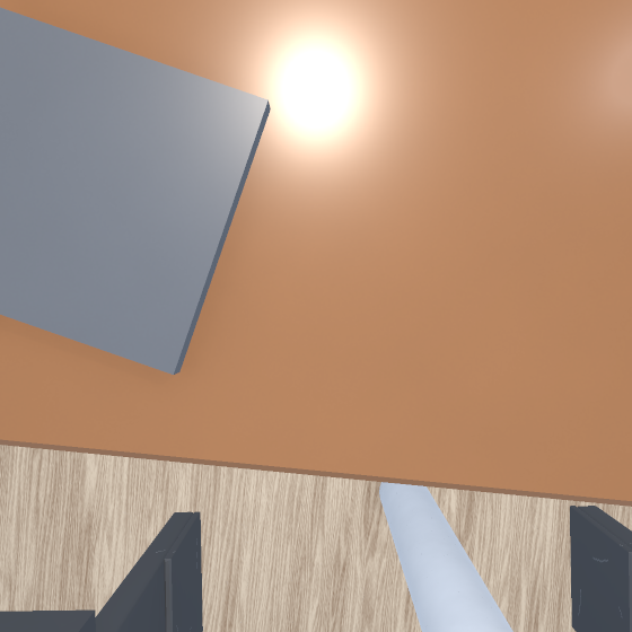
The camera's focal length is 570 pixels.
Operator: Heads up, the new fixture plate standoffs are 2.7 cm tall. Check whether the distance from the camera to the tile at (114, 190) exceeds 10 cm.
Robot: yes
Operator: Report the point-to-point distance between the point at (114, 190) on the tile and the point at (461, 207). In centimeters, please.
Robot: 9.1 cm
